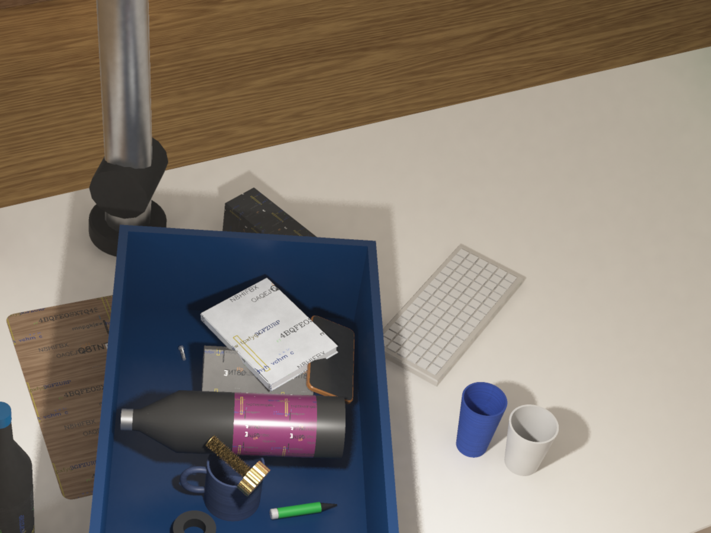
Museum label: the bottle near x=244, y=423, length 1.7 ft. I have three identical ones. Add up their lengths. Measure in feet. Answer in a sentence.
That would be 5.1 ft.
